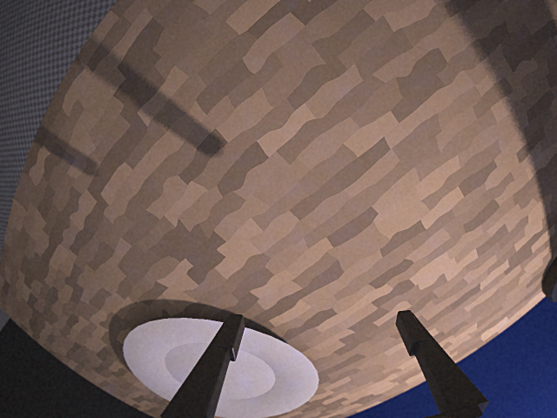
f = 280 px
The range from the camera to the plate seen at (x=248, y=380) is 28.7 centimeters.
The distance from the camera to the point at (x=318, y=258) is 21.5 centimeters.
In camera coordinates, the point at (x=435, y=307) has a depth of 24.3 centimeters.
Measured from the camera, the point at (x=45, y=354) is 46.2 centimeters away.
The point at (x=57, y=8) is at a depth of 68.1 centimeters.
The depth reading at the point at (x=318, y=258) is 21.5 centimeters.
